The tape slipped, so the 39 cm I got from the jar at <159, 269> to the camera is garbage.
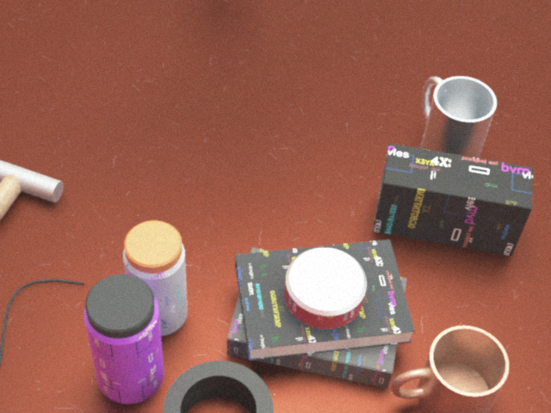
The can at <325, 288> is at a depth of 100 cm.
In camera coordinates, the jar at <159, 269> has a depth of 96 cm.
